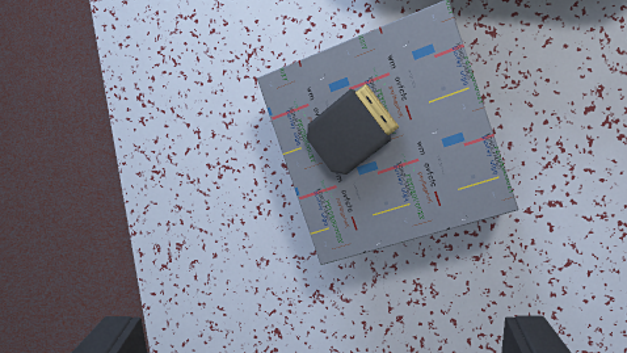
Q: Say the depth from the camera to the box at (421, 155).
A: The box at (421, 155) sits about 30.3 cm away.
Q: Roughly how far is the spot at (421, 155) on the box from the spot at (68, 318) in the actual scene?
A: I get 141.8 cm.
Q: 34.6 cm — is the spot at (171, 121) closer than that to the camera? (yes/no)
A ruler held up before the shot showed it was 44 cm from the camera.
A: no
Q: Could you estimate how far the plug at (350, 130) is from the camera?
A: 30.3 cm.
